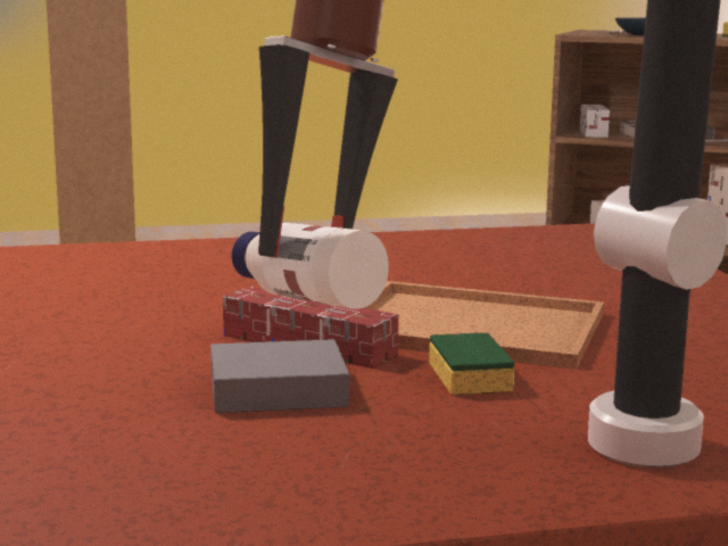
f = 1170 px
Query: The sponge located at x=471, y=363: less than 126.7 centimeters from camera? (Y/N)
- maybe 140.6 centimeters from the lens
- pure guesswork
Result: Y
